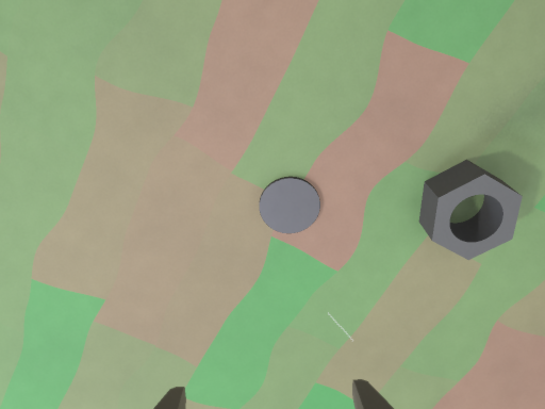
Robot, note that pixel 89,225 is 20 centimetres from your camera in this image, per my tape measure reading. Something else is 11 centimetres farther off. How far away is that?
Going by the figure you gave, it's 31 centimetres.

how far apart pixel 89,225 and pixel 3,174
It comes to 4 centimetres.

